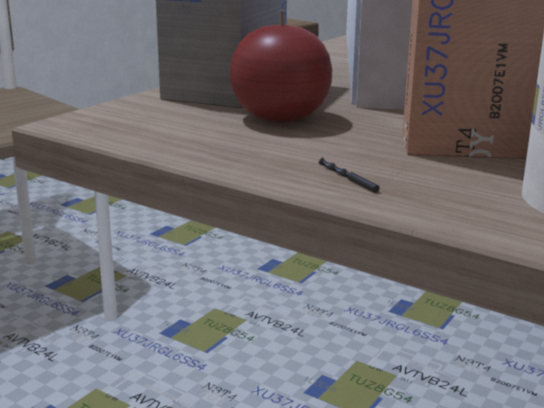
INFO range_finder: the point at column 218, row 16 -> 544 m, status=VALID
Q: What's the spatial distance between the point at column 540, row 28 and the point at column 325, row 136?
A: 149 millimeters
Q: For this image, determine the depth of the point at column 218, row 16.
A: That 544 m doesn't fit this picture. I'd estimate 544 millimeters.
